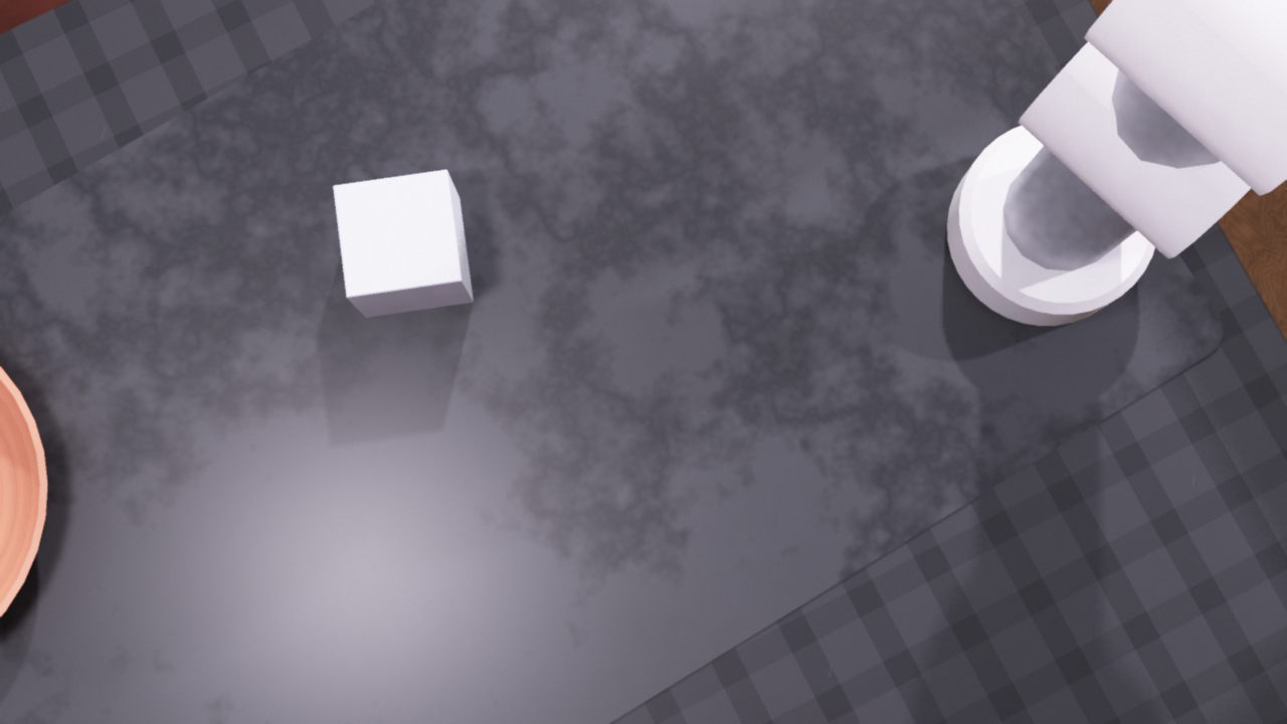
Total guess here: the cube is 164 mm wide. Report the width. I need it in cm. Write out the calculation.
Depth ≈ 65.0 cm
Endpoints: (341, 253), (463, 235)
Size in the image = √((463 - 341)² + (253 - 235)²) = 123 px
Focal length ≈ 1630 px
Actual size = depth · size in the image / focal length = 65.0 · 123 / 1630 = 4.9 cm
